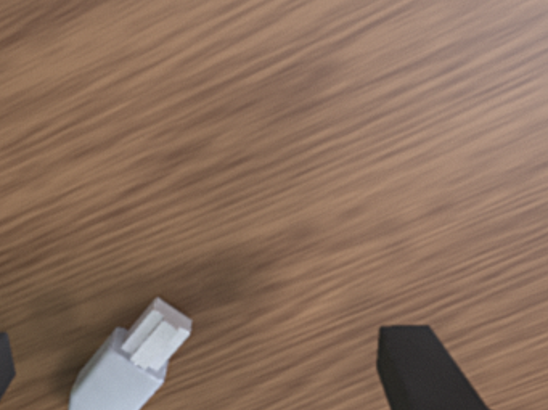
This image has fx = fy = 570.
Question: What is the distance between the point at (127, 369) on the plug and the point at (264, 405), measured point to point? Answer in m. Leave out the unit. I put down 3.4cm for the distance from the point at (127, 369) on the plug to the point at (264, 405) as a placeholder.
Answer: 0.044

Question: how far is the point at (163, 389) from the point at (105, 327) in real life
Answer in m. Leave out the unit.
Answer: 0.026

